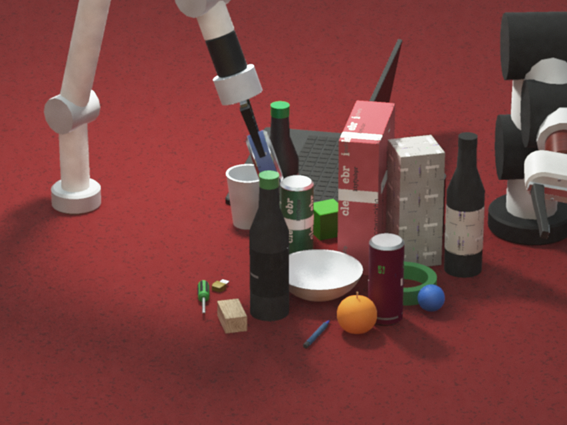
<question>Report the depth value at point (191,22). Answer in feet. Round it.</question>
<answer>15 ft.</answer>
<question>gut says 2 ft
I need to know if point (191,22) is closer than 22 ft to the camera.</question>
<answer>Yes.</answer>
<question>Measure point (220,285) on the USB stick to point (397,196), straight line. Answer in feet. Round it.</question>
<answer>1 ft.</answer>
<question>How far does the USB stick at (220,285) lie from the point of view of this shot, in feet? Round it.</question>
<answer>11 ft.</answer>
